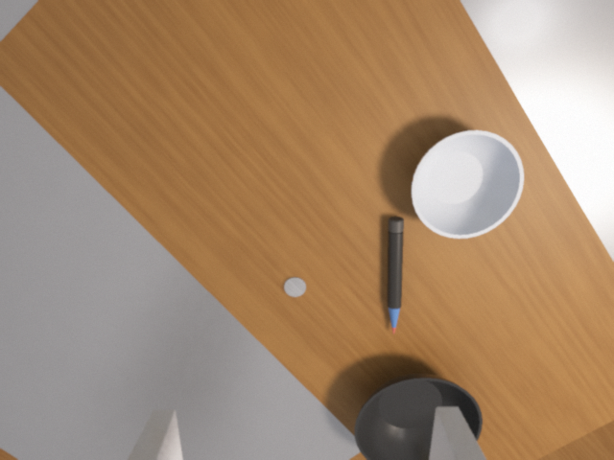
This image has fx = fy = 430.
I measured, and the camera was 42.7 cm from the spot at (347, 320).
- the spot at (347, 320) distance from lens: 42.7 cm
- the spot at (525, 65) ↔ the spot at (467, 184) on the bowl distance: 10.3 cm
